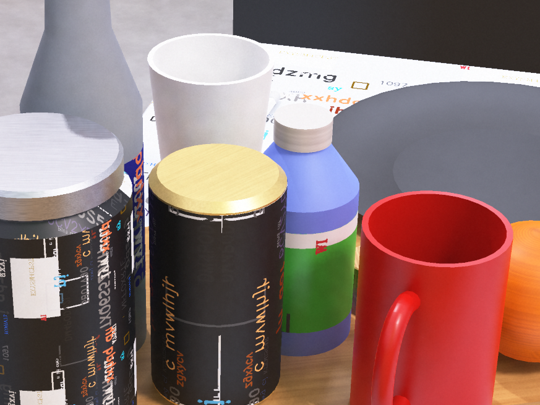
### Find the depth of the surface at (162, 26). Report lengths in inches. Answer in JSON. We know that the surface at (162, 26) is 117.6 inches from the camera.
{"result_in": 117.6}

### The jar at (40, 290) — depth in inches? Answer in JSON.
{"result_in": 24.5}

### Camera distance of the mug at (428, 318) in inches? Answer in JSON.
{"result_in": 26.2}

